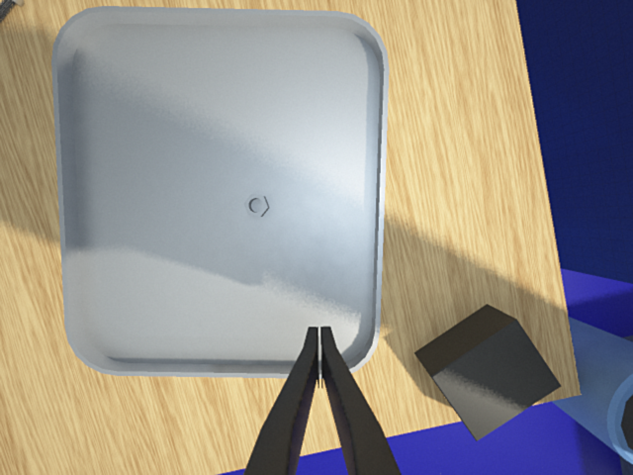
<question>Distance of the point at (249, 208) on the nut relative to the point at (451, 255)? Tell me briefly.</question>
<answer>About 0.164 m.</answer>
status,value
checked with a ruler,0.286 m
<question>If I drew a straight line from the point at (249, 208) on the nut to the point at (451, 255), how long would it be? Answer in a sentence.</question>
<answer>It comes to 0.286 m.</answer>
